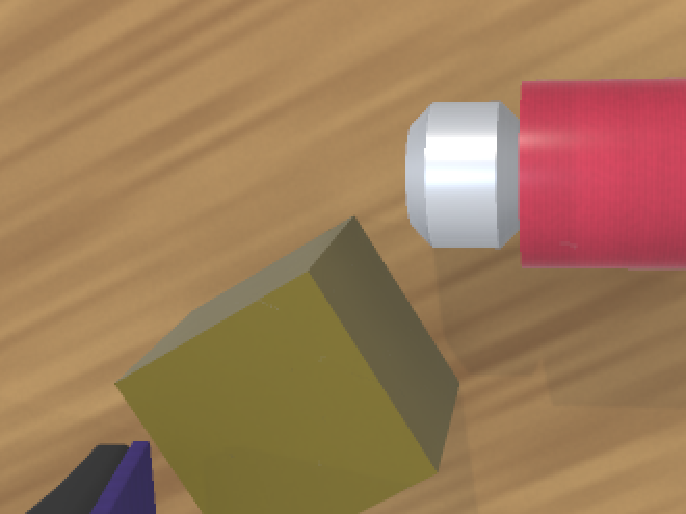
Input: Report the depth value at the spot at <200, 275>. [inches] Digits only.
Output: 6.3
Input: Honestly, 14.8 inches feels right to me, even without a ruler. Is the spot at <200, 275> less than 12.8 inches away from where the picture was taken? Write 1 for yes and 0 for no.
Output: 1
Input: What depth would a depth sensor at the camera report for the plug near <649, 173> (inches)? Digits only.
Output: 4.8
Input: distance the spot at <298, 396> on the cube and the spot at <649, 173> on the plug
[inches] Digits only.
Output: 1.9
